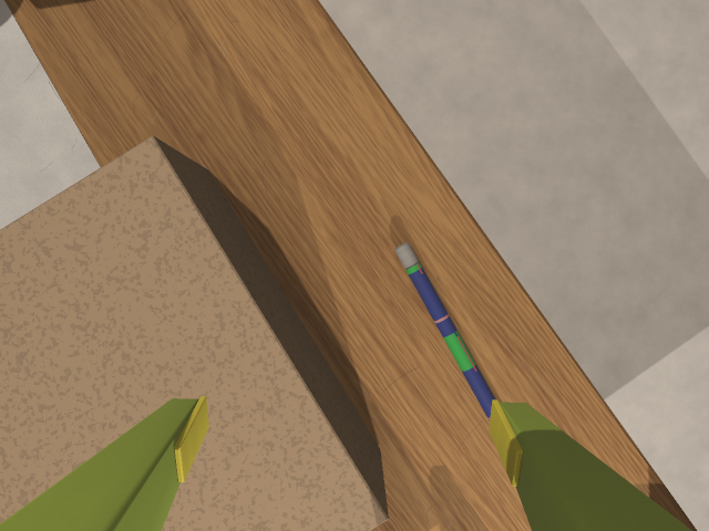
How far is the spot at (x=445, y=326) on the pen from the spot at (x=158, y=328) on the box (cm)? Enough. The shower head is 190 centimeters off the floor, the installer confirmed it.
15.4 cm
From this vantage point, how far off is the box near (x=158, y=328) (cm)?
20.8 cm
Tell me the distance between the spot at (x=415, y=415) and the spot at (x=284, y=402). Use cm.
10.9 cm
